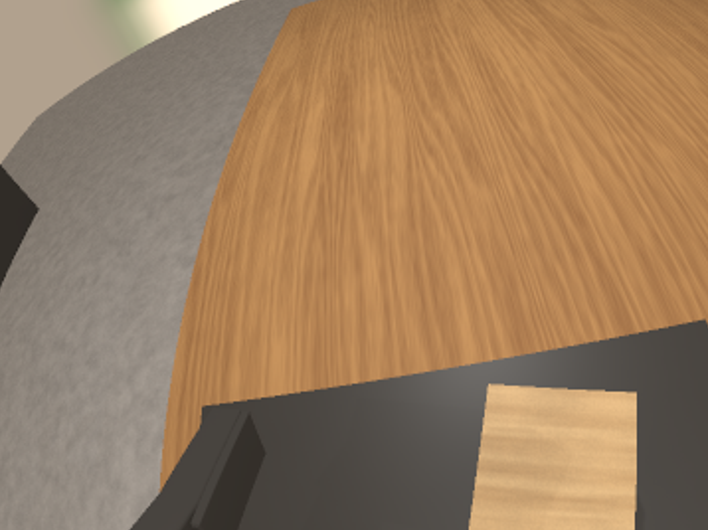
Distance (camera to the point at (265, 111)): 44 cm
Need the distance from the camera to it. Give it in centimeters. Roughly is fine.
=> 44
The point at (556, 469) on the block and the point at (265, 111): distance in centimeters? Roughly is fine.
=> 42
